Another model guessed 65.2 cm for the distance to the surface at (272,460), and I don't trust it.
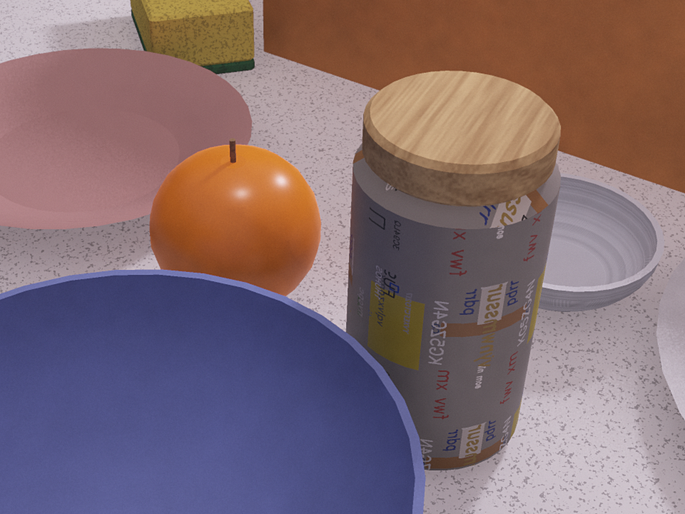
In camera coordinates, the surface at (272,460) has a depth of 38.1 cm.
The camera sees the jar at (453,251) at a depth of 33.5 cm.
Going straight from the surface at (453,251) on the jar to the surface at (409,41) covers 28.9 cm.
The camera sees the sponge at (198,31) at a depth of 61.9 cm.
